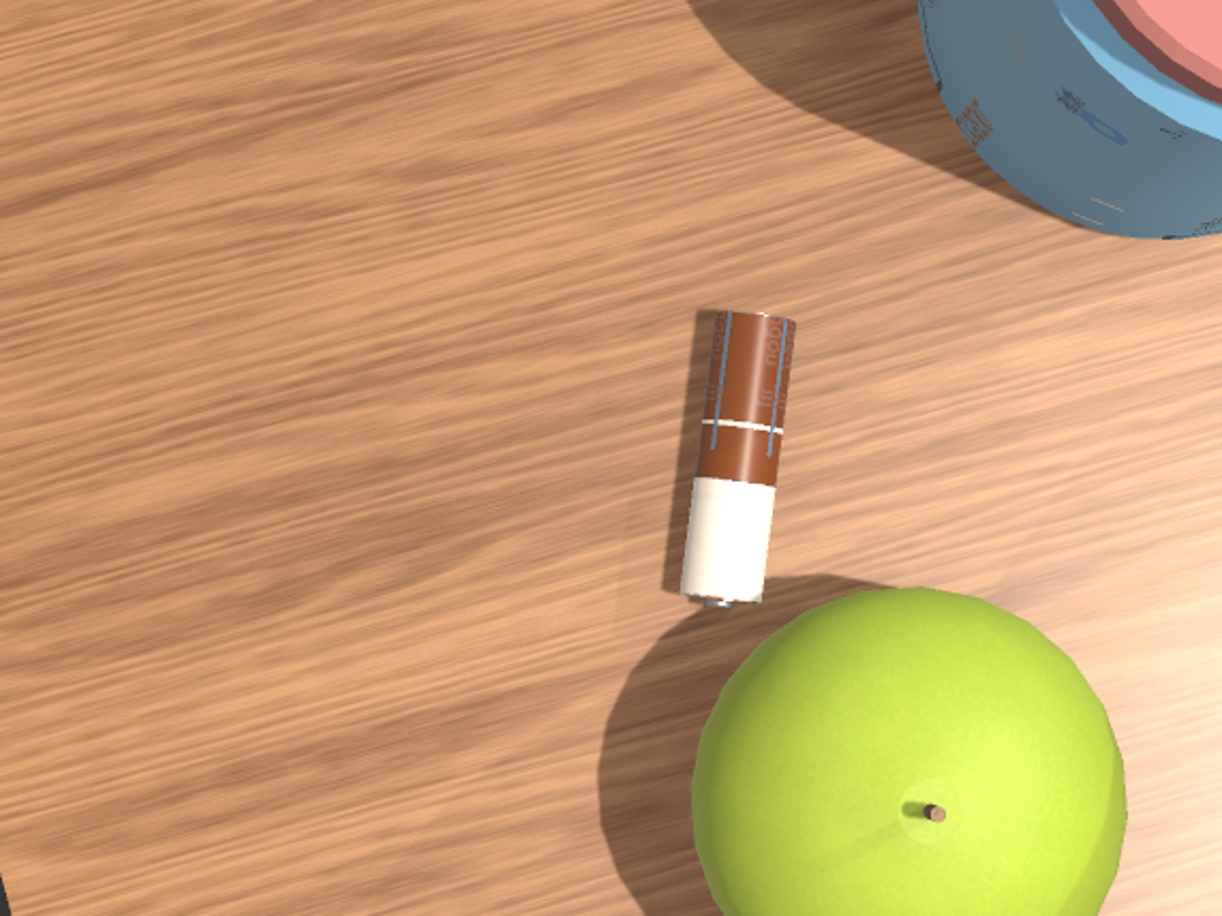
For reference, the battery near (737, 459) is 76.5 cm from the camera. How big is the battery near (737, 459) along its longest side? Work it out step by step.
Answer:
Depth ≈ 76.5 cm (given)
Endpoints: (719, 607), (756, 314)
Size in pixels = sqrt((756 - 719)^2 + (607 - 314)^2) = 295 px
Focal length ≈ 4040 px
True size = depth * size in pixels / focal length = 76.5 * 295 / 4040 = 5.6 cm
